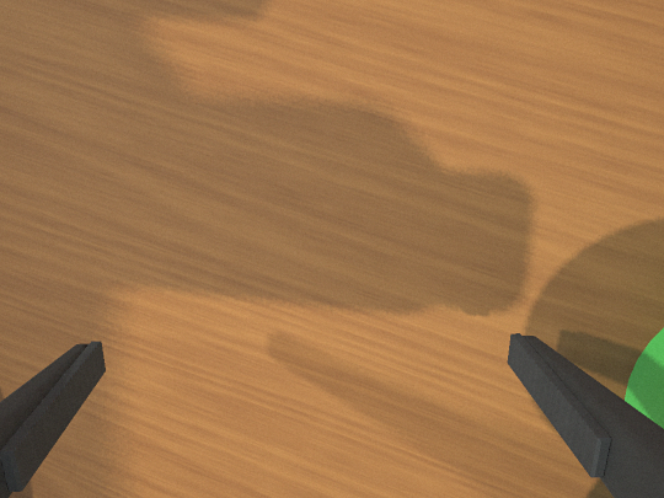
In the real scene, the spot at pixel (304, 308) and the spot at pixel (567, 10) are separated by 4.1 inches, point to point.
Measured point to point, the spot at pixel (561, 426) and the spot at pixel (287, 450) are 3.8 inches apart.
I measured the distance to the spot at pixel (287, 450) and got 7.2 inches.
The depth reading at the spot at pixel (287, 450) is 7.2 inches.
